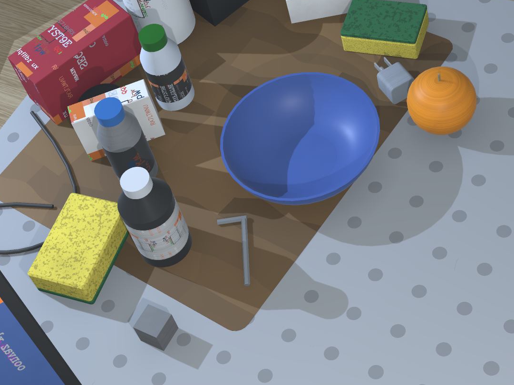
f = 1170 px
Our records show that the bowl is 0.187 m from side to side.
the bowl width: 0.187 m
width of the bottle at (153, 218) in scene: 0.062 m
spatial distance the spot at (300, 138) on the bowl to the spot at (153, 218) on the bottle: 0.238 m
